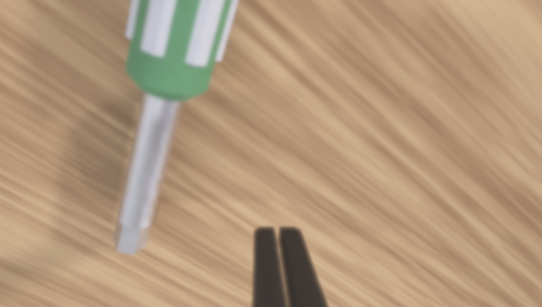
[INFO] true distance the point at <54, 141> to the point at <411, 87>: 9.7 cm.
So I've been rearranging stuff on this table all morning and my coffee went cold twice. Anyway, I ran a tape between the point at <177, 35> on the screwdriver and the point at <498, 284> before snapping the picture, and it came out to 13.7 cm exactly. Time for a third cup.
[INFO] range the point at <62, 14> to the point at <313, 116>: 6.7 cm.
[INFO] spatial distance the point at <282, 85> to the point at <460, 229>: 7.6 cm.
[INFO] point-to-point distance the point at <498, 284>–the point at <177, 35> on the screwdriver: 13.7 cm.
